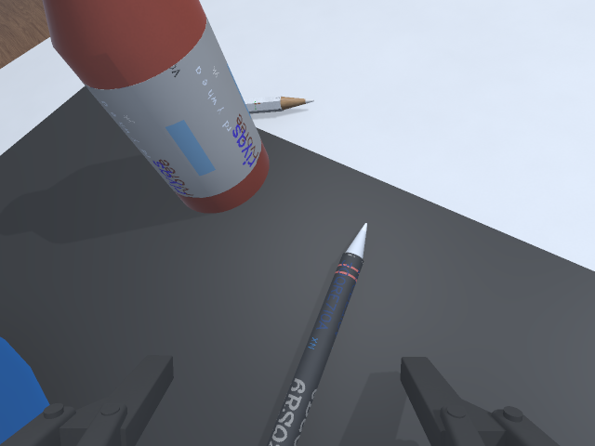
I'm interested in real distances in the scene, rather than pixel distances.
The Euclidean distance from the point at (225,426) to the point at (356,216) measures 109 millimetres.
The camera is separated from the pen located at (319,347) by 152 millimetres.
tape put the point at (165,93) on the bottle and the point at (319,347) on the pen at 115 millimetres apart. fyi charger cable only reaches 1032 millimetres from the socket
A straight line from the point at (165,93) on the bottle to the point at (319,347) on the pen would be 115 millimetres long.
